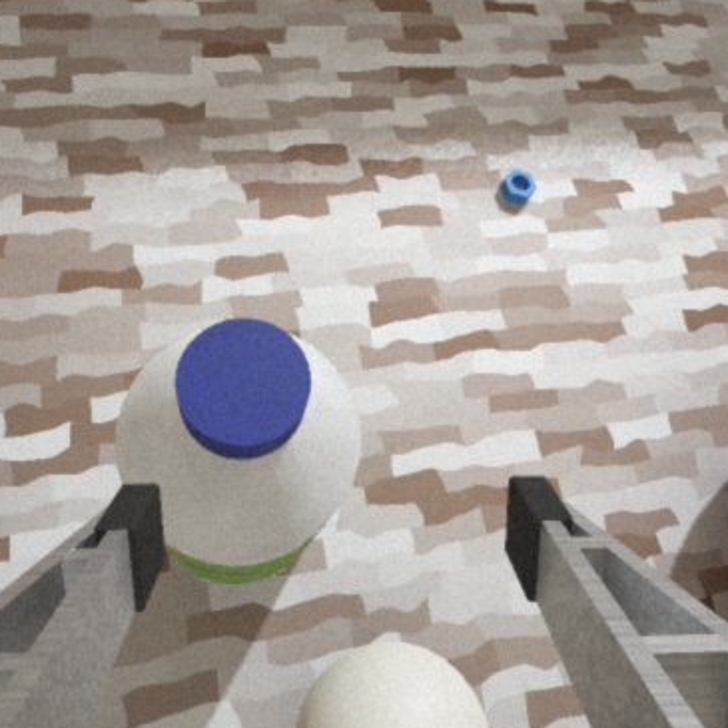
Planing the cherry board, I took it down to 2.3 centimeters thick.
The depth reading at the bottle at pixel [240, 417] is 15 centimeters.
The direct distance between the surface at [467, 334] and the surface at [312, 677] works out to 17 centimeters.
